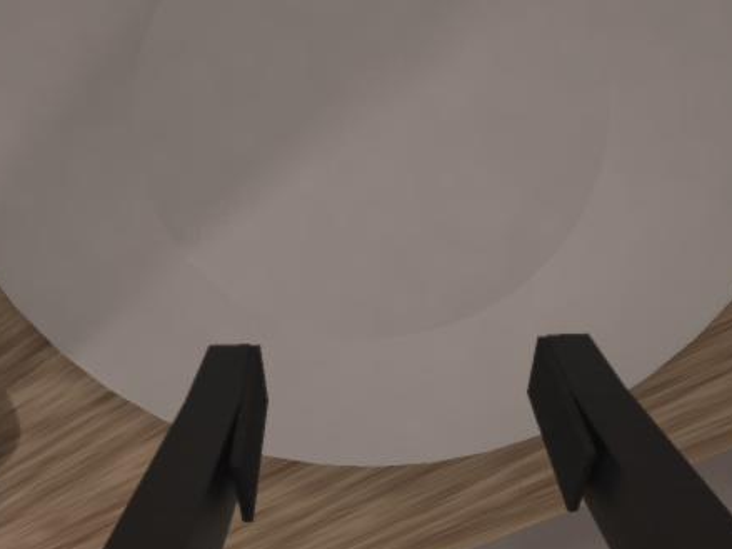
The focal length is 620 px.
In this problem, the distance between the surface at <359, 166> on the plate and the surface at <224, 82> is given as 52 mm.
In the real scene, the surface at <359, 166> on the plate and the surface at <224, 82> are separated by 52 mm, point to point.
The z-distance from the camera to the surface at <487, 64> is 194 mm.
